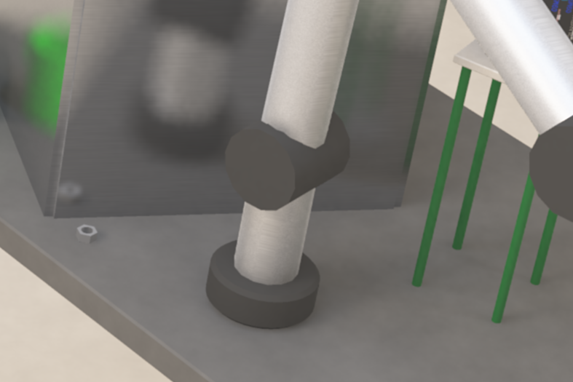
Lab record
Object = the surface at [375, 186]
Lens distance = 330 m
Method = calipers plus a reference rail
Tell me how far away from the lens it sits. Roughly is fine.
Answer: That 330 m doesn't fit this picture. I'd estimate 2.4 m.
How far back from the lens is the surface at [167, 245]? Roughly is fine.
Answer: 2.3 m
